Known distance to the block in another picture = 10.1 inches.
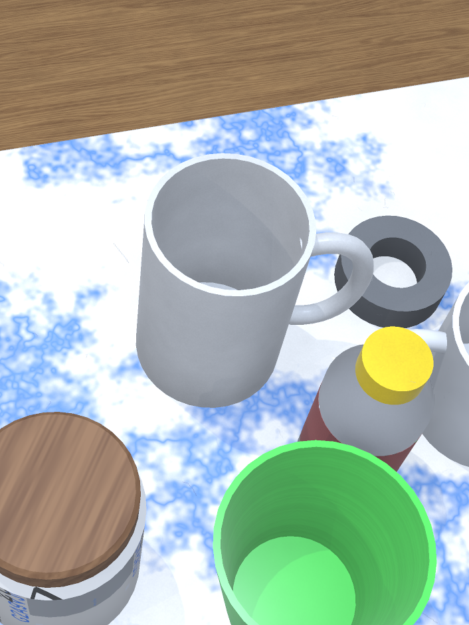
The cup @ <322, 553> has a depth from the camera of 19.9 inches.
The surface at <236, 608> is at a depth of 16.2 inches.
